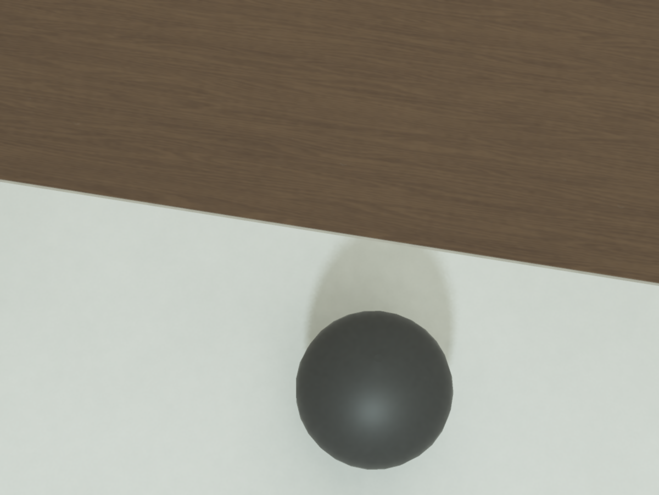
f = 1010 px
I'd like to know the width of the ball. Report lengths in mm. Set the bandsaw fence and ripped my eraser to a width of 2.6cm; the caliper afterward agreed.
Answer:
38
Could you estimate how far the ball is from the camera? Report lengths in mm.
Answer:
237
